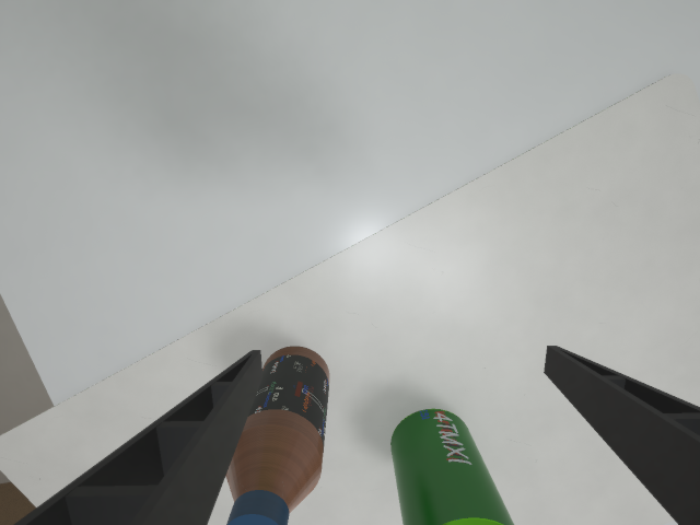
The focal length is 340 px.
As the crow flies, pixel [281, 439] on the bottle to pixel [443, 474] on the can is 0.123 meters.
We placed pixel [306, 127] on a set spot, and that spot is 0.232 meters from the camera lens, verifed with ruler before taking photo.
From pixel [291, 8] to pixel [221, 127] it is 0.087 meters.
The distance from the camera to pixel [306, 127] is 0.232 meters.
